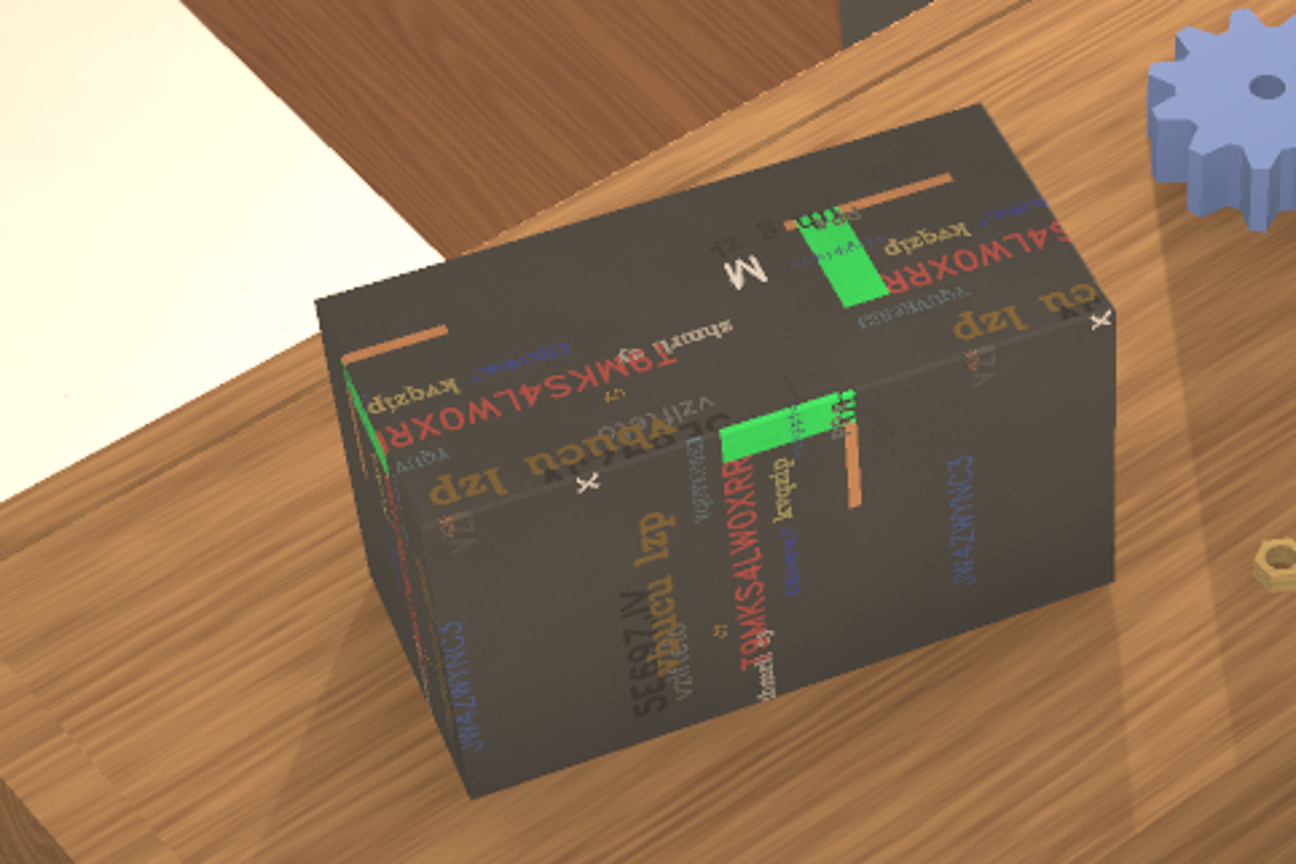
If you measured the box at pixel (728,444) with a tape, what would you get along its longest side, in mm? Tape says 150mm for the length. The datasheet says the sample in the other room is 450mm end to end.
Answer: 150mm
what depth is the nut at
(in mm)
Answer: 798mm
